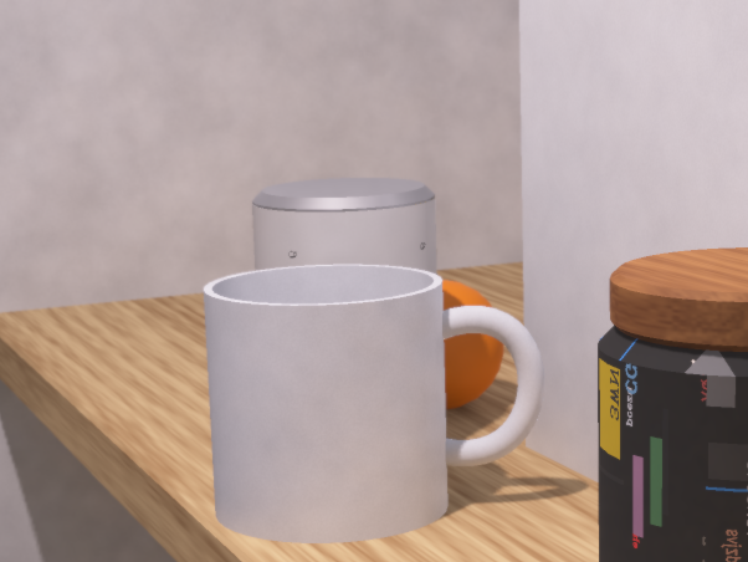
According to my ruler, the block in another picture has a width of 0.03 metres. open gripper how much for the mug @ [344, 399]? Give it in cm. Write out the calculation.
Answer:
Distance from the camera ≈ 69.1 cm
Endpoints: (211, 410), (543, 392)
Size in the image = √((543 − 211)² + (410 − 392)²) = 332 px
Focal length ≈ 1910 px
True size = distance from the camera × size in the image / focal length = 69.1 × 332 / 1910 = 12.0 cm
